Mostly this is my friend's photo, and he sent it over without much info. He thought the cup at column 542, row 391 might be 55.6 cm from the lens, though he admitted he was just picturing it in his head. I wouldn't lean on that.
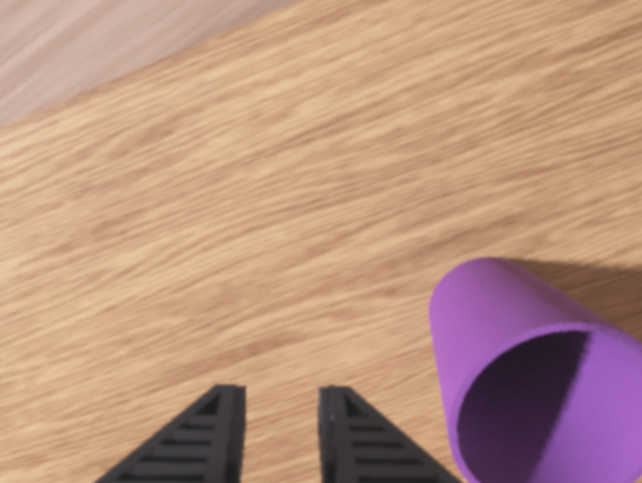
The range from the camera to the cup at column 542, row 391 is 30.6 cm.
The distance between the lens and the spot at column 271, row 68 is 29.3 cm.
